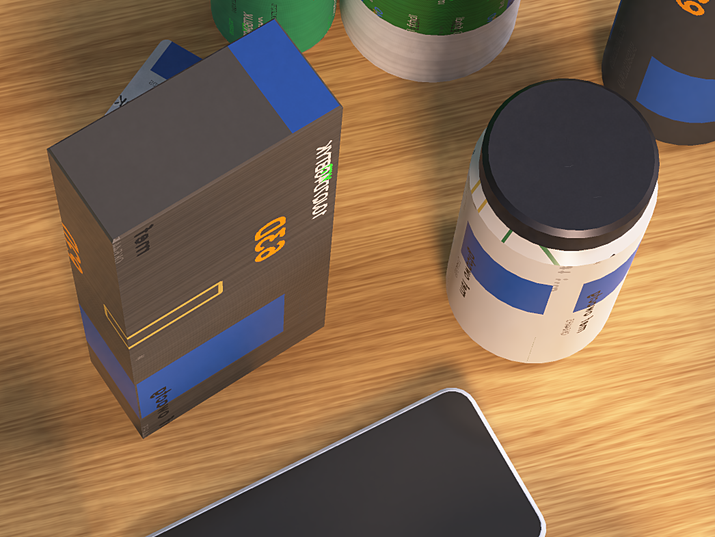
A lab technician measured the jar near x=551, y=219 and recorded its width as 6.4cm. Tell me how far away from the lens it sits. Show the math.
True size: about 6.4 cm, as given
Opposite edges: (463, 191), (636, 249)
Apparent size = sqrt((636 - 463)^2 + (249 - 191)^2) = 182 px
Focal length: about 2060 px
Distance from the camera = focal length * true size / apparent size = 2060 * 6.4 / 182 = 72.4 cm
